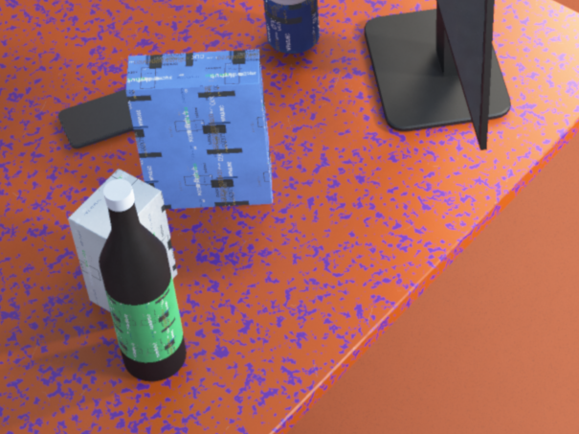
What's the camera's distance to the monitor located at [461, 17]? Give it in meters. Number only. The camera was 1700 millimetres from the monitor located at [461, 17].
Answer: 1.7
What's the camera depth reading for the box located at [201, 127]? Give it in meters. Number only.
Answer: 1.74
